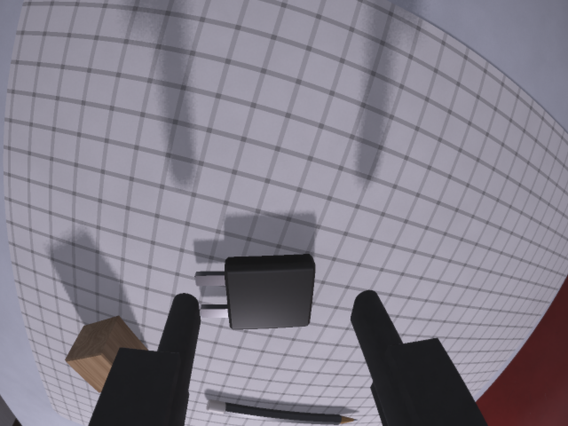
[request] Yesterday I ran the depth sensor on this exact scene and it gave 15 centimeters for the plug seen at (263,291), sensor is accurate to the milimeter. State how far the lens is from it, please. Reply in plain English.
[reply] Measured from the camera, the plug seen at (263,291) is 15 centimeters away.
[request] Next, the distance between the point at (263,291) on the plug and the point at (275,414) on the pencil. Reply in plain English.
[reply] Straight-line distance, the point at (263,291) on the plug to the point at (275,414) on the pencil: 14 centimeters.
